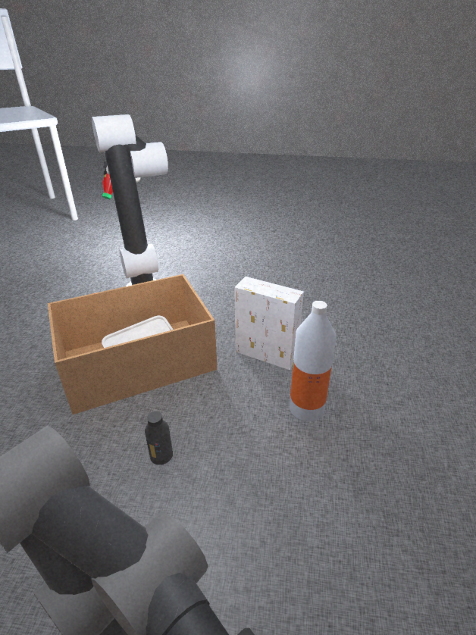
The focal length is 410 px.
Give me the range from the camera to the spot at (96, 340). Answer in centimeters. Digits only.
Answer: 123.6
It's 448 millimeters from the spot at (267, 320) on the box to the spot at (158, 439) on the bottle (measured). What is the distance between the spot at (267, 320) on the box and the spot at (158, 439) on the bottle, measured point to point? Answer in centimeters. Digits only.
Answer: 44.8
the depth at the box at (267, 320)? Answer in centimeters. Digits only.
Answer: 118.9
